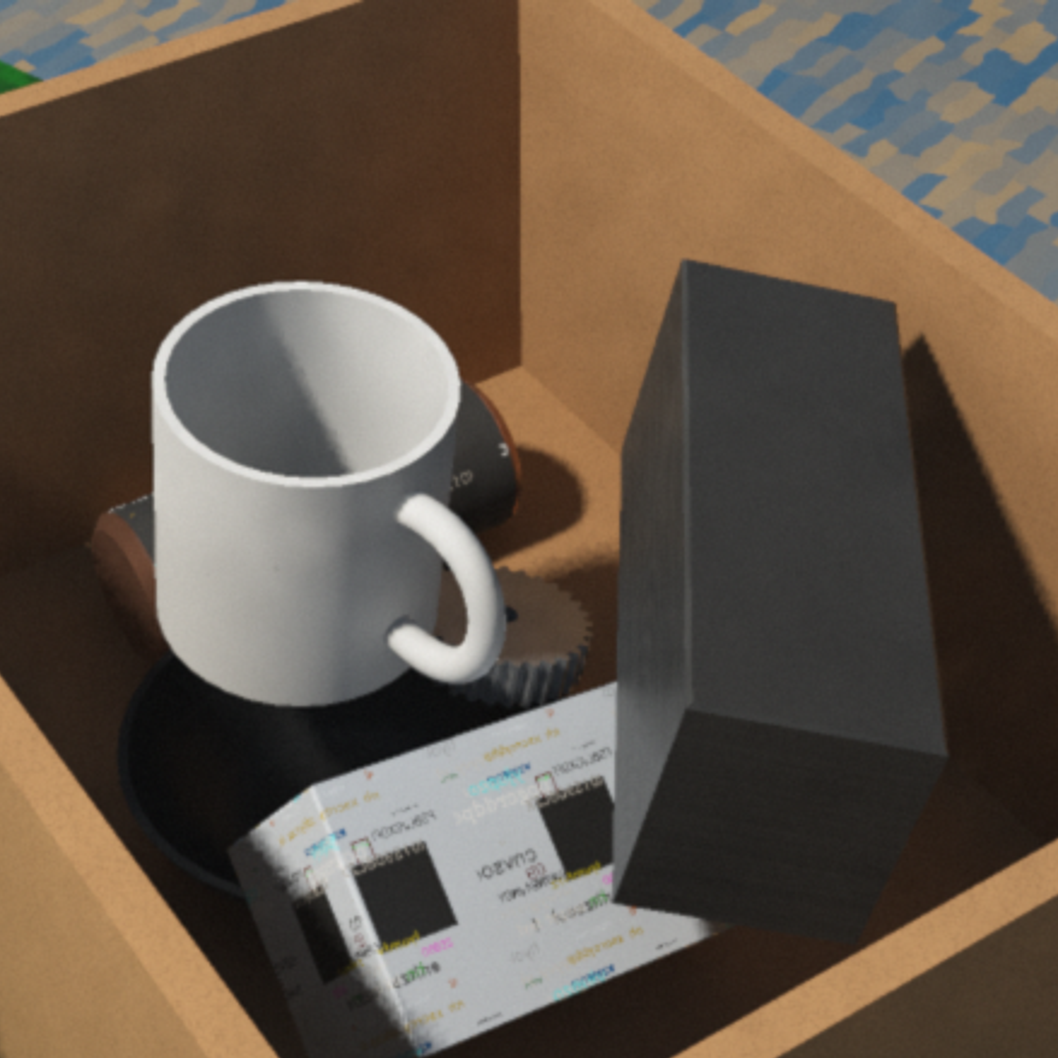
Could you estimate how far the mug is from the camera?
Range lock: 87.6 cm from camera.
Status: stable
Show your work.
Distance ≈ 87.6 cm (from the question)
No estimate is needed, so the answer is 87.6 cm.
